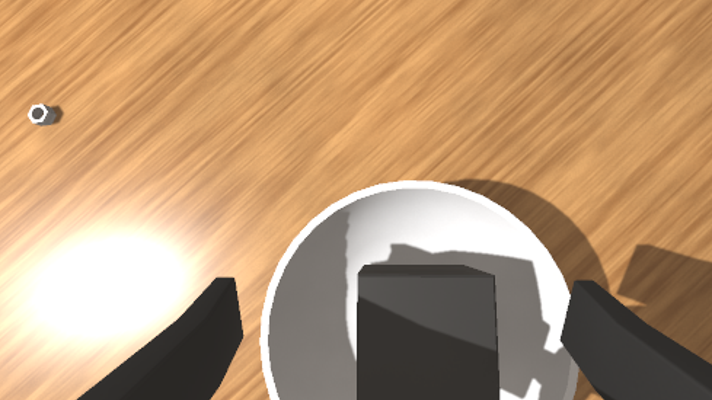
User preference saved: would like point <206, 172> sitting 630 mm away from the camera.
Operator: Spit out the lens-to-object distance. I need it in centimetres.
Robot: Roughly 17.7 centimeters.
